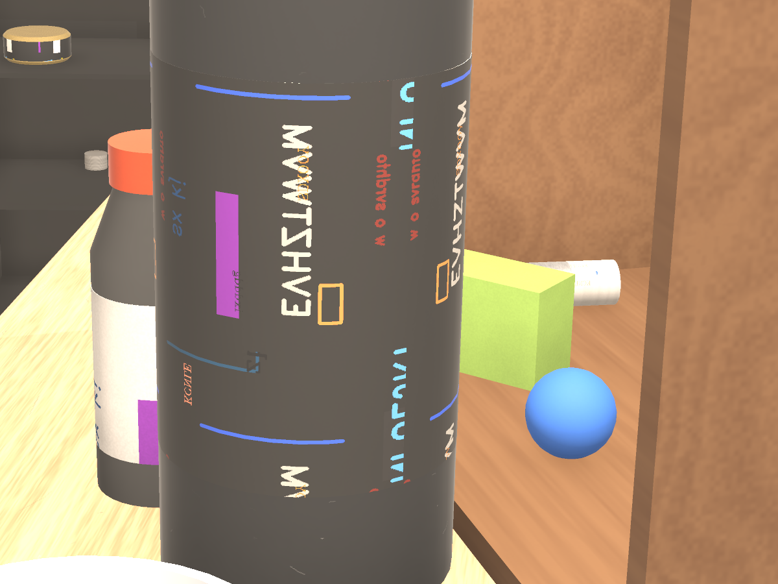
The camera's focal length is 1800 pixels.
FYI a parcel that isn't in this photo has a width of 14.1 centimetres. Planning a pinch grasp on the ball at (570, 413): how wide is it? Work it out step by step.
Distance ≈ 58.1 cm
Edge pixels: (525, 413), (616, 413)
Apparent size = 616 − 525 = 91 px
Physical size = distance × apparent size / focal length = 58.1 × 91 / 1800 = 2.9 cm
